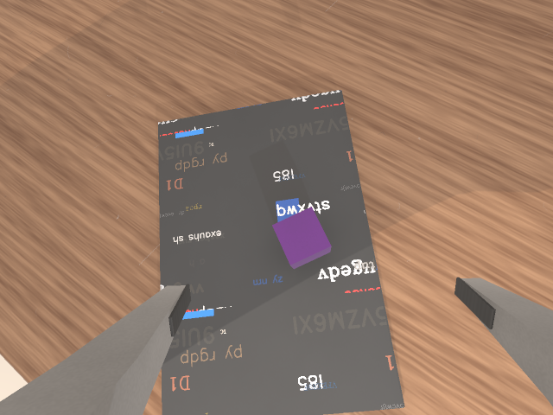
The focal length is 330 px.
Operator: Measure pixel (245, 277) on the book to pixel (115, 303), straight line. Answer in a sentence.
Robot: It's about 9.5 centimeters.
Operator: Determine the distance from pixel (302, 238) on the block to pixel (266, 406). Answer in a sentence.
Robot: I get 9.8 centimeters.
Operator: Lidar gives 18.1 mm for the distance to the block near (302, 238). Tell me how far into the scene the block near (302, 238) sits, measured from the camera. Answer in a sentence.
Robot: About 18.1 centimeters, going by the photo. Is 18.1 mm a typo?
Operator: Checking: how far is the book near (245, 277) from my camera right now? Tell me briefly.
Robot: Somewhere near 20.4 centimeters.
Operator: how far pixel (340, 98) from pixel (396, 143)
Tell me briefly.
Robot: Just about 5 centimeters.
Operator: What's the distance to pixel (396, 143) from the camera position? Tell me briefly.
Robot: 22.5 centimeters from the camera.
